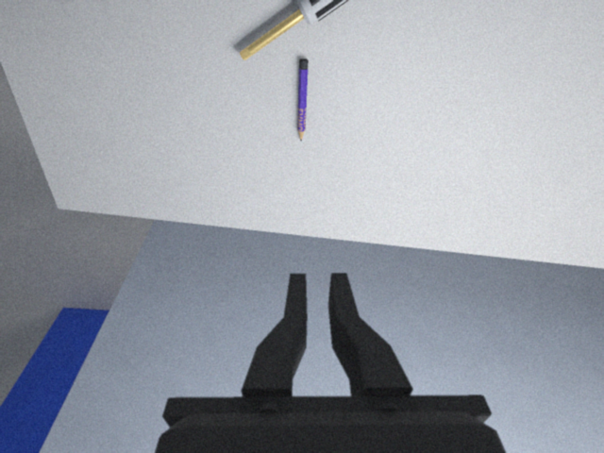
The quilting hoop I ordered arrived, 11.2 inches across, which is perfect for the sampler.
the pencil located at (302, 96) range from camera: 13.2 inches
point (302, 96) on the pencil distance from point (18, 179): 59.8 inches
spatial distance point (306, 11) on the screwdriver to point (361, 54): 3 inches
